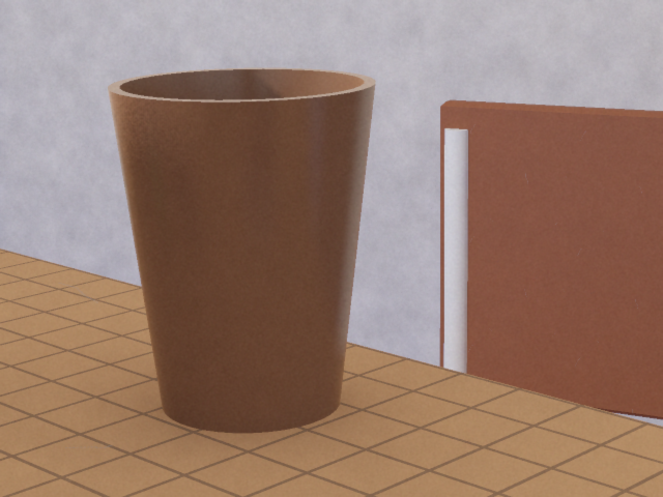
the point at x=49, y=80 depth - 280.7 centimeters.
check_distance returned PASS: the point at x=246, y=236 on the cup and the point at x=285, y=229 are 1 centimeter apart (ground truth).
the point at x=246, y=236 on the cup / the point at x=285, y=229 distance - 1 centimeter.
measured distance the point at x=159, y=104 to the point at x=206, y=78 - 5.9 centimeters.
